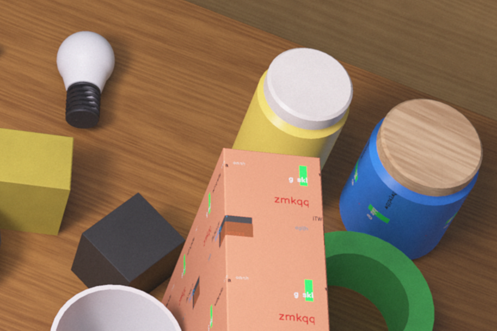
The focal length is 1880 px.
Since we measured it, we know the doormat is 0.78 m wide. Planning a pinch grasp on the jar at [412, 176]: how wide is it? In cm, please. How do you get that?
Depth: about 133.2 cm
Opposite edges: (363, 150), (463, 201)
Apparent size = sqrt((463 - 363)^2 + (201 - 150)^2) = 112 px
True size = depth * apparent size / focal length = 133.2 * 112 / 1880 = 7.9 cm
